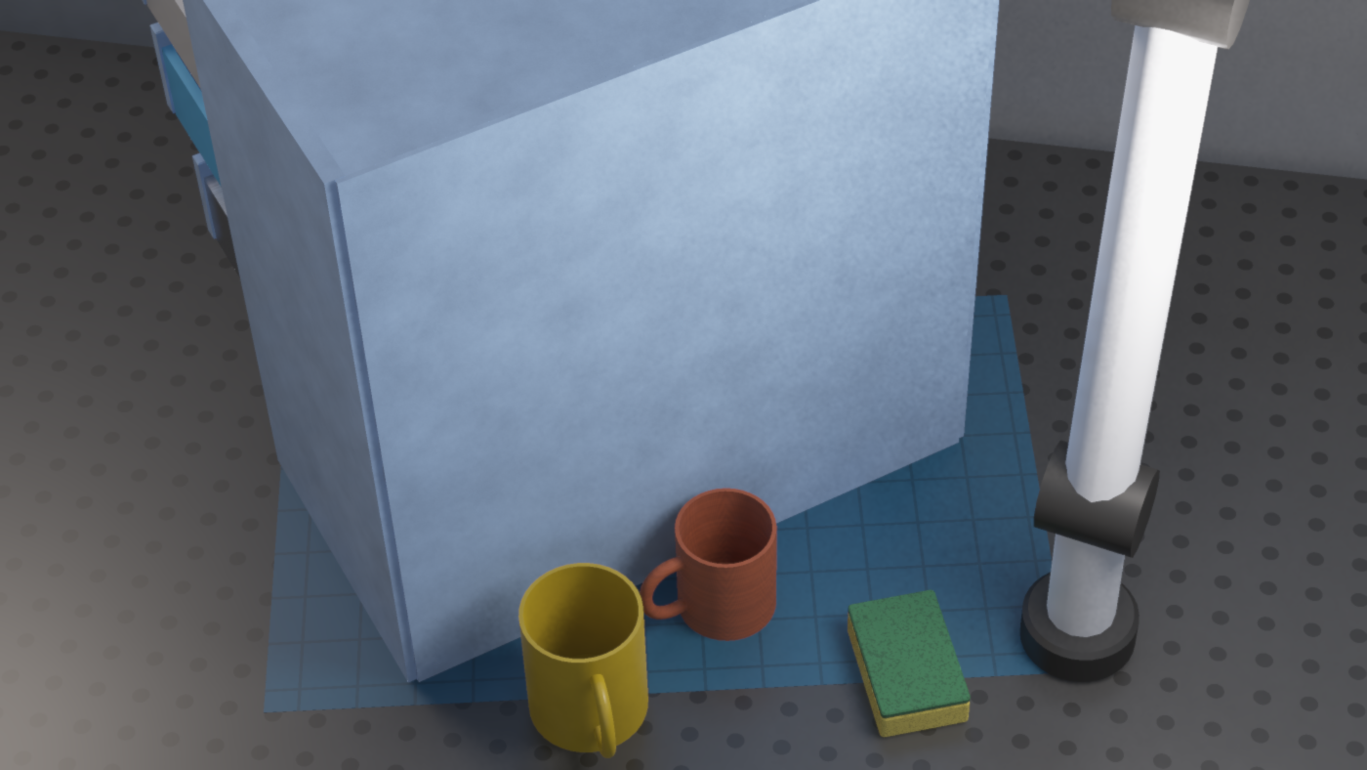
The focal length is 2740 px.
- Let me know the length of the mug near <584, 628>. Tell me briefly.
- My estimate is 0.14 m.
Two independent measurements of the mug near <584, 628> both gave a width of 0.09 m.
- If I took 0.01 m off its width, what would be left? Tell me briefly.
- That comes to 0.08 m.
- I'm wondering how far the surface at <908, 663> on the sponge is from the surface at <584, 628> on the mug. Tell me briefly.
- It comes to 0.25 m.
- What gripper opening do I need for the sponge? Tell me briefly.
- 0.07 m wide.
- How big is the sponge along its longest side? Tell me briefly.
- It's 0.11 m long.
